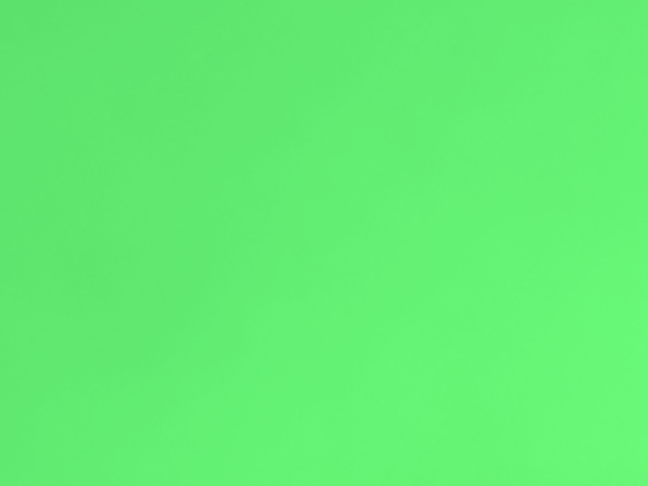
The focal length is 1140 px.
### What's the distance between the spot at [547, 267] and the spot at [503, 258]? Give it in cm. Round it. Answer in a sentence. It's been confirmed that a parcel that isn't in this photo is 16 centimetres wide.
The spot at [547, 267] and the spot at [503, 258] are 1 centimetre apart.

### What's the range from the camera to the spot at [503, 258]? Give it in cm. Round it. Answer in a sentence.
The spot at [503, 258] is at a depth of 24 centimetres.

